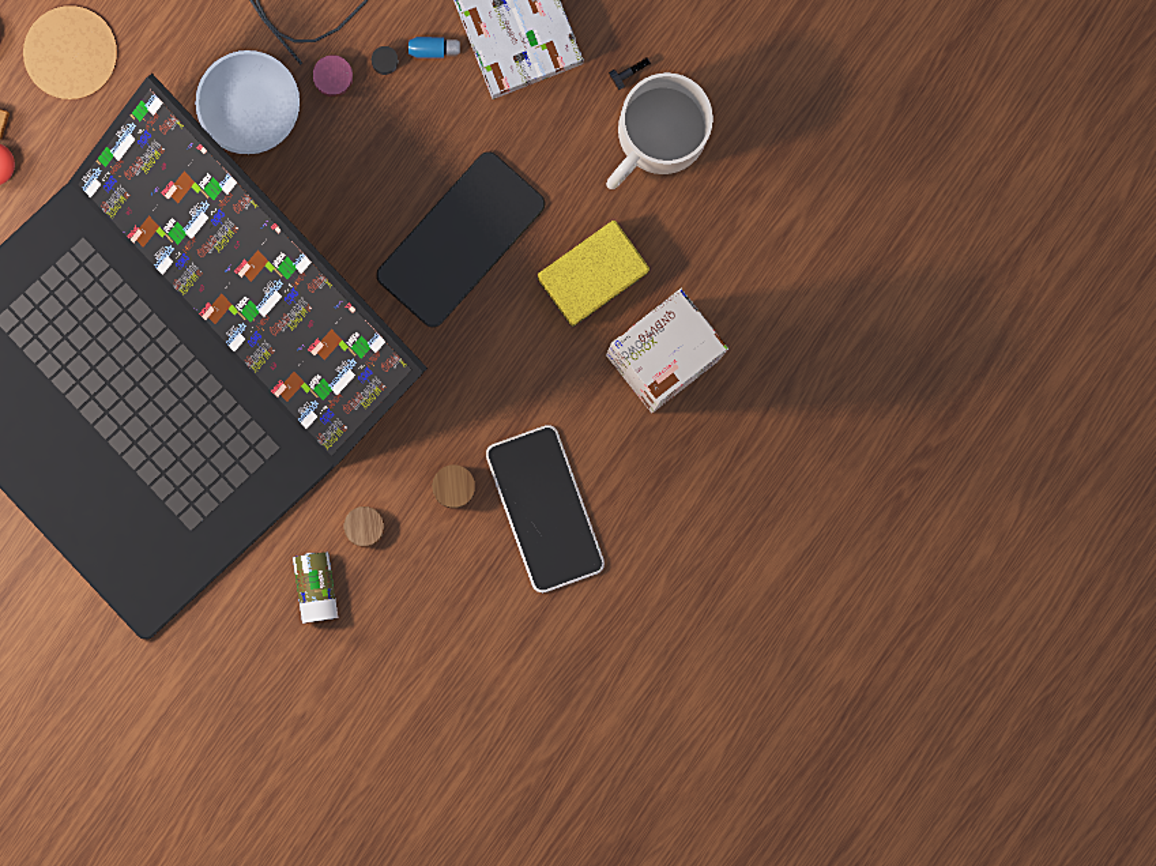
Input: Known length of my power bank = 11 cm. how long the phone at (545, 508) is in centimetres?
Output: 14
